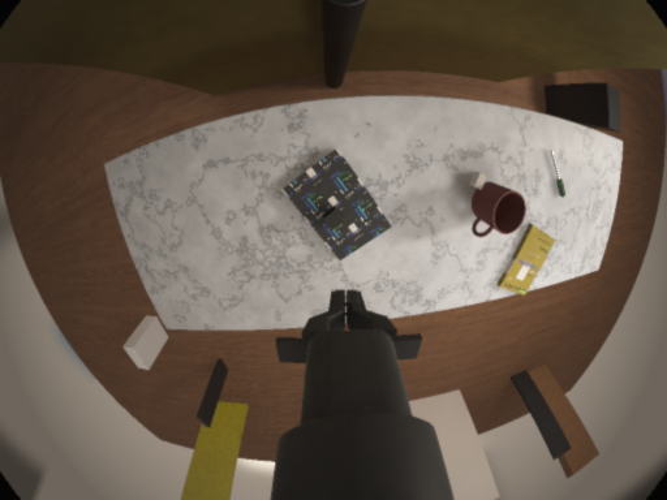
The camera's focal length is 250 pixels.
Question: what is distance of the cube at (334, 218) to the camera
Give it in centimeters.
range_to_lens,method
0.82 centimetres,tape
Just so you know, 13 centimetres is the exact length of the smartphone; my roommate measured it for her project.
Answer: I think there's been a mix-up: it looks like 44 centimetres, not 0.82 centimetres.

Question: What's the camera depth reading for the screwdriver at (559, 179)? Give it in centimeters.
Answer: 43 centimetres.

